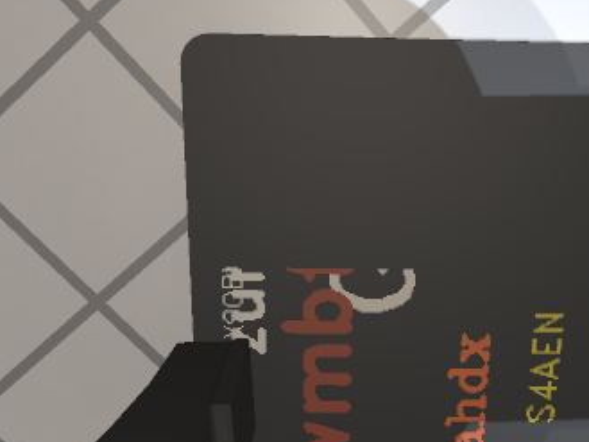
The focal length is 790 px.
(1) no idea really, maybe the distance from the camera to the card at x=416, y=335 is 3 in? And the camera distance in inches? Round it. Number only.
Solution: 4
